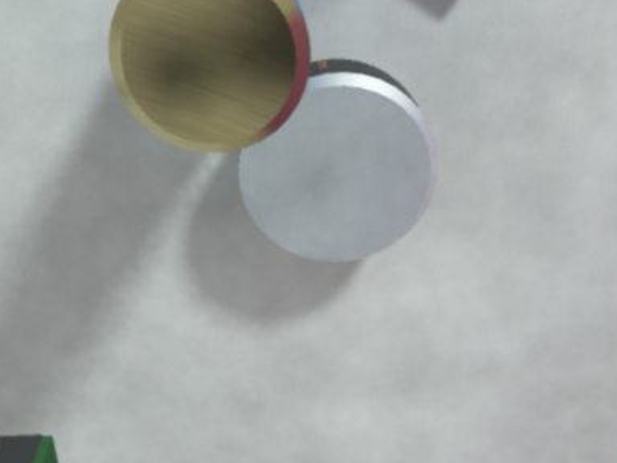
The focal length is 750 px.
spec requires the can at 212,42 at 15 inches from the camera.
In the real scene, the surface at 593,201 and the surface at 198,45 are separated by 9.5 inches, point to point.
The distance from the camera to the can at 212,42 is 7.6 inches.
